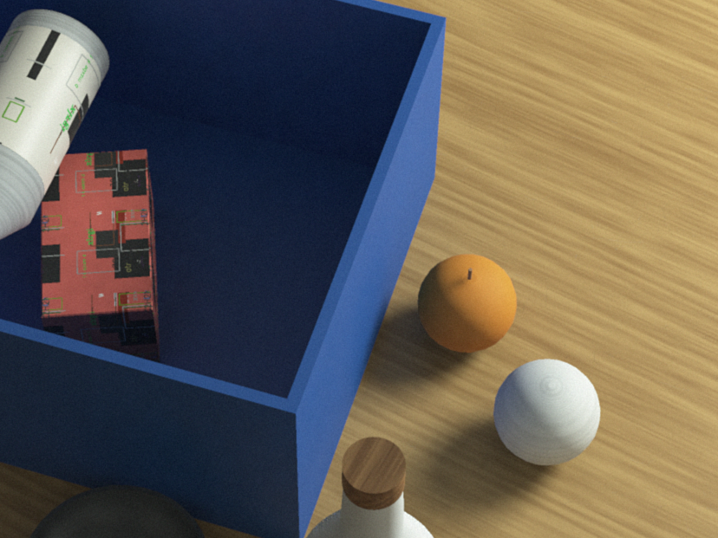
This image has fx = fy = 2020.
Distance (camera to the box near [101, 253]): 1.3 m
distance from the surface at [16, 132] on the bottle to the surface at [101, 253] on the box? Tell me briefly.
Straight line: 0.1 m.
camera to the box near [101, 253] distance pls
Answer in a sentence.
That's 1.3 m.
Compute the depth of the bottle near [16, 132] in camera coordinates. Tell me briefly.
1.27 m.
